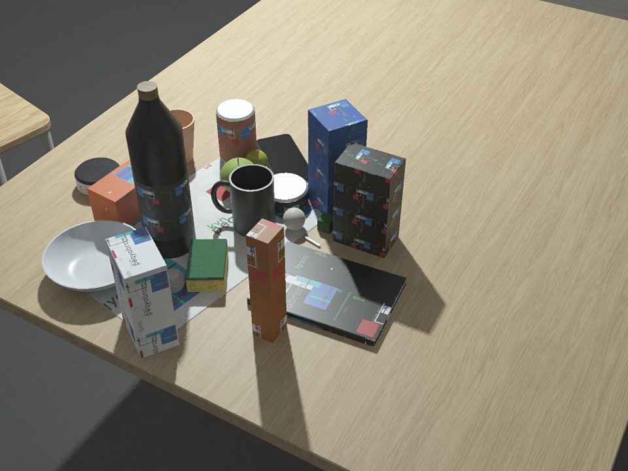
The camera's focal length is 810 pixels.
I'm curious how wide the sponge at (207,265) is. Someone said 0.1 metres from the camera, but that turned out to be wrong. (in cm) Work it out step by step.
Distance from the camera ~ 132.5 cm
Opposite edges: (187, 265), (226, 265)
Span in the image = 226 - 187 = 39 px
Real span = distance from the camera * span in the image / focal length = 132.5 * 39 / 810 = 6.4 cm
